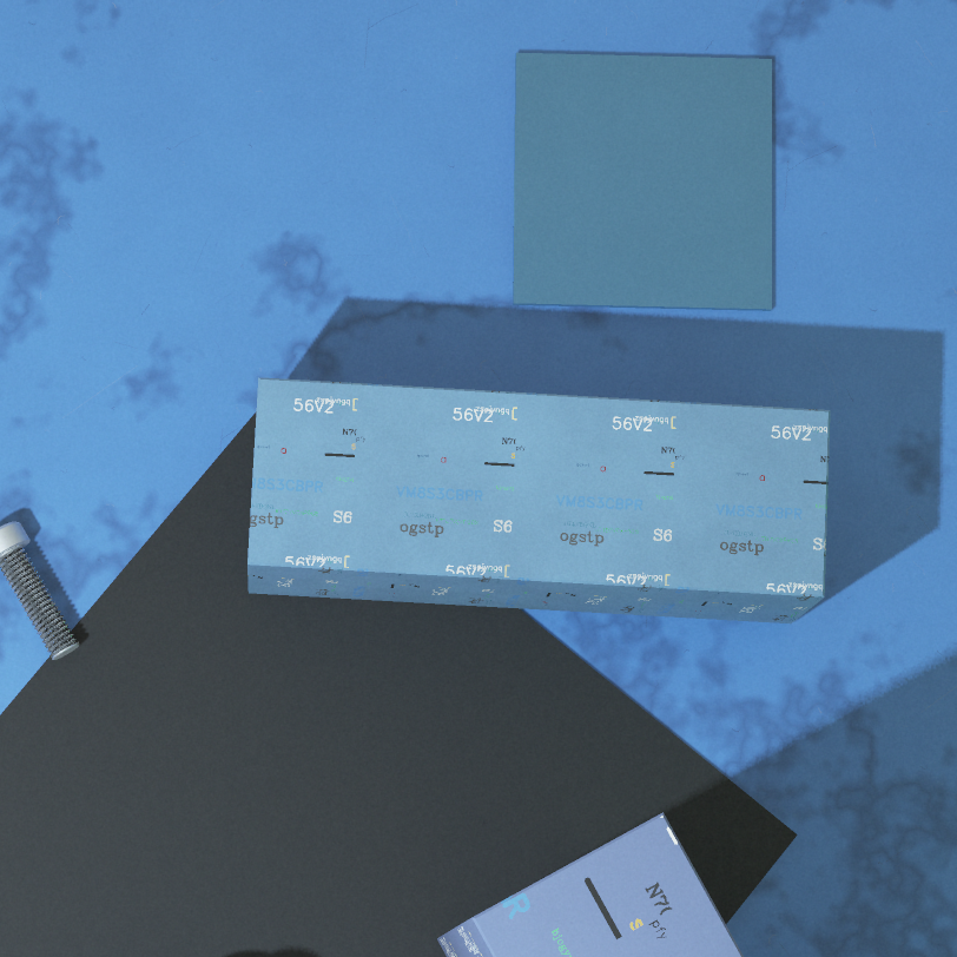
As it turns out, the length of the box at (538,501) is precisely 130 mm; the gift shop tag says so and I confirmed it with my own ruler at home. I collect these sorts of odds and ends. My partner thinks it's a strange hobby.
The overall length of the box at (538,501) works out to 130 mm.
